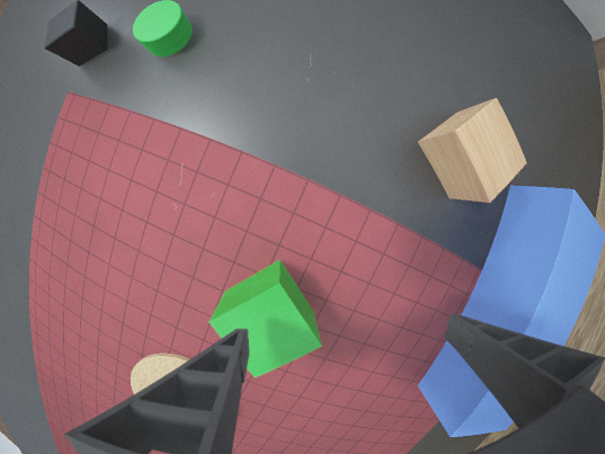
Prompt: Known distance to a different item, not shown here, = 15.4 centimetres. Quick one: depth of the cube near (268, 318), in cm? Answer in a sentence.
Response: The camera is separated from the cube near (268, 318) by 12.6 centimetres.

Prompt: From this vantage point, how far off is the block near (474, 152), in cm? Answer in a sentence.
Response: The distance from the camera to the block near (474, 152) is 11.9 centimetres.

